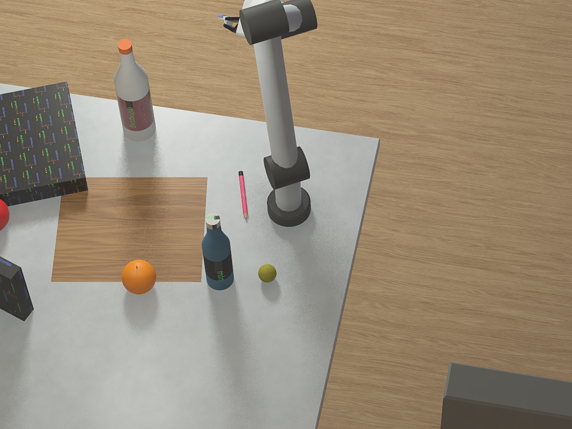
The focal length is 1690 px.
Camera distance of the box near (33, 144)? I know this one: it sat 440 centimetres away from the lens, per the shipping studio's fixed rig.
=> 440 centimetres.
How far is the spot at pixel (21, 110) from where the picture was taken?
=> 446 centimetres.
